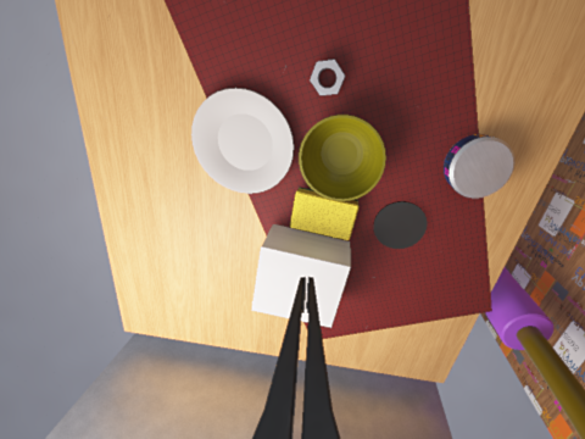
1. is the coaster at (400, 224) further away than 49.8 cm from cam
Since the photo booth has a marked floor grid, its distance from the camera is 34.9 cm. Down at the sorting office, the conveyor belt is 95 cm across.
no
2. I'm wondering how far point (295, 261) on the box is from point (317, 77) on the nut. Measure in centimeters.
19.9
